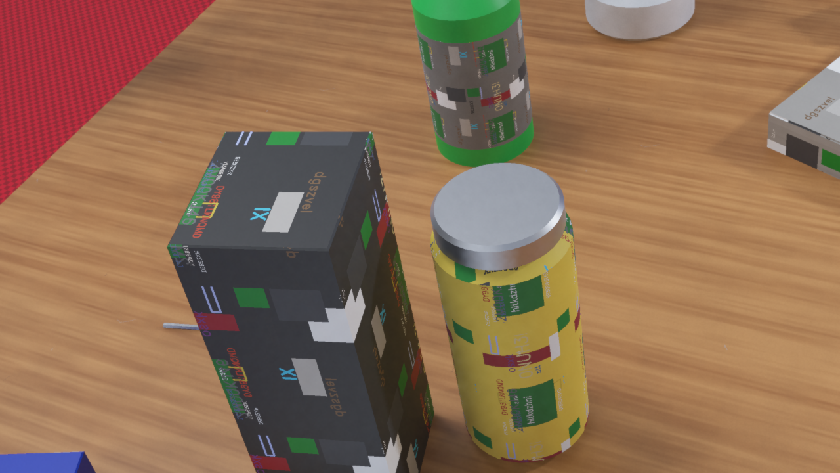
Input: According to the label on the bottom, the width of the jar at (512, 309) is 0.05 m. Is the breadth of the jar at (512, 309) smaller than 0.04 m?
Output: no
